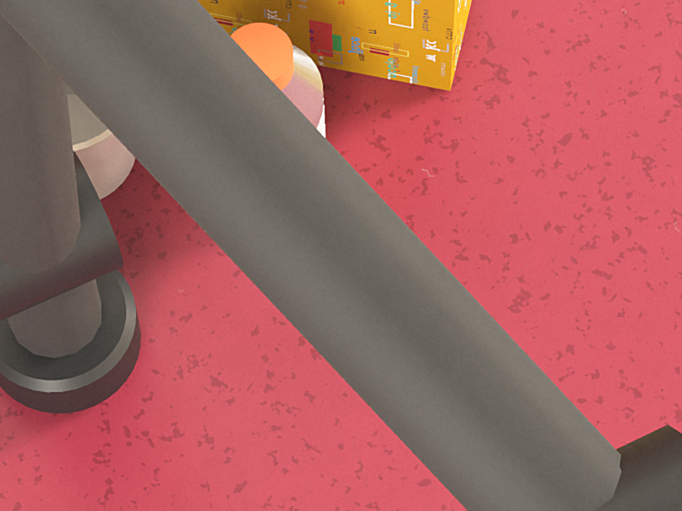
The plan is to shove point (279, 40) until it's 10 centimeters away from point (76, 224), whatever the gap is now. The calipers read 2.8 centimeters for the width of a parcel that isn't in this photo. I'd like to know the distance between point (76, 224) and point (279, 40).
13.9 centimeters.

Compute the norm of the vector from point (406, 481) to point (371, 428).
3 centimeters.

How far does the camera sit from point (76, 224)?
104.3 centimeters.

